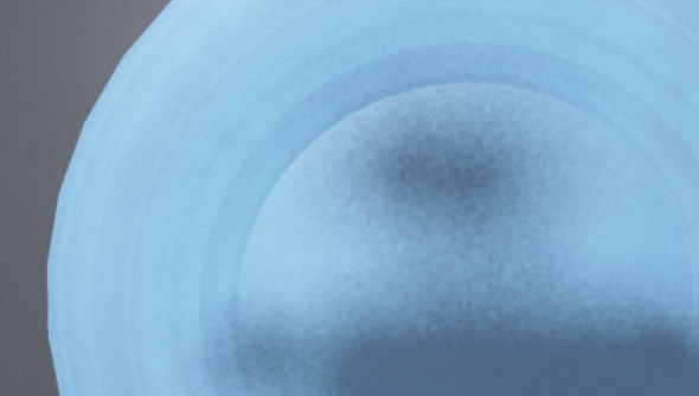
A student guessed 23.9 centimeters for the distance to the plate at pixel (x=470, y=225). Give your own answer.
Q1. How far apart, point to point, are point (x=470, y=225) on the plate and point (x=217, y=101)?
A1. 8.5 centimeters

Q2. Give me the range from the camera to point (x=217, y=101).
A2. 18.8 centimeters

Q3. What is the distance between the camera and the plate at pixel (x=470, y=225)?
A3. 19.8 centimeters

